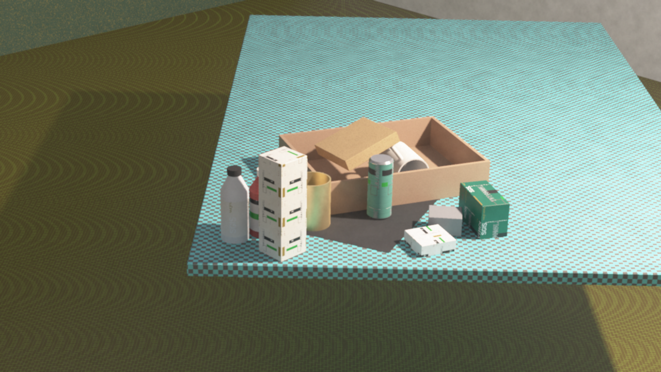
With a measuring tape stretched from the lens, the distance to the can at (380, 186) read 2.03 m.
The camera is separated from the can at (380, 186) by 2.03 m.
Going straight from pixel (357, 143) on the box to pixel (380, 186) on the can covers 0.14 m.
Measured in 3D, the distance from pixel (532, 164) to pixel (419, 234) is 0.43 m.
